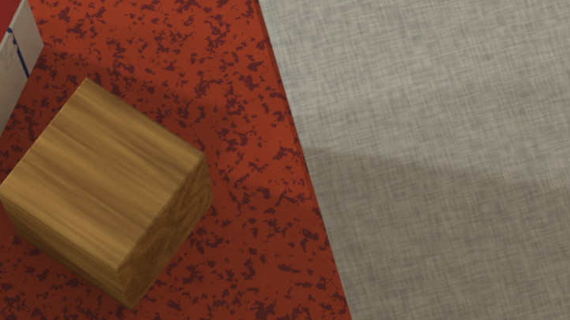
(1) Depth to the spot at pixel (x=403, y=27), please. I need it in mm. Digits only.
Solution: 1561
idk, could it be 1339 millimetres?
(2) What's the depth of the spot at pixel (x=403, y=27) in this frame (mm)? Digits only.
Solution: 1561
